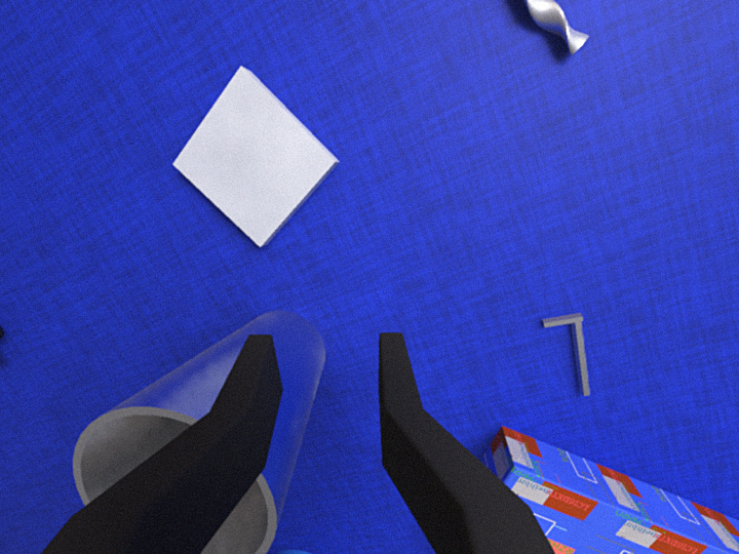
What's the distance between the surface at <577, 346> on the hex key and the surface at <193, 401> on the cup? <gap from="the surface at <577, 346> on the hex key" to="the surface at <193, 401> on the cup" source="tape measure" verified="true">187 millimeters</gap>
187 millimeters
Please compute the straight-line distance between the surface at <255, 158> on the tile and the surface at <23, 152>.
149 millimeters
